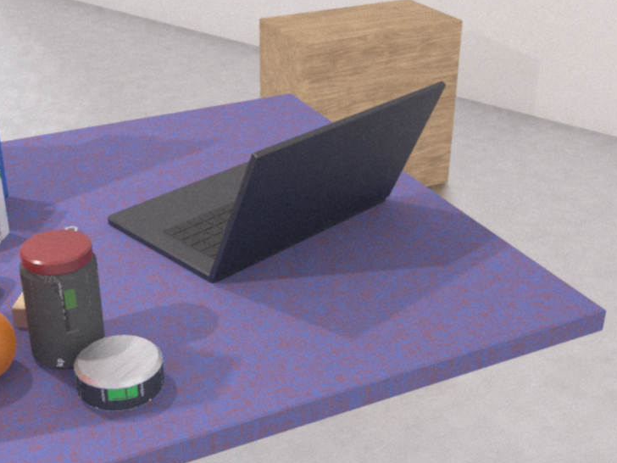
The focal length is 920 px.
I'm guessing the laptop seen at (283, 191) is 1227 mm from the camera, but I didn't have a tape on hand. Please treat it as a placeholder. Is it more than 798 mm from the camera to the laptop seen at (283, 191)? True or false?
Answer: true
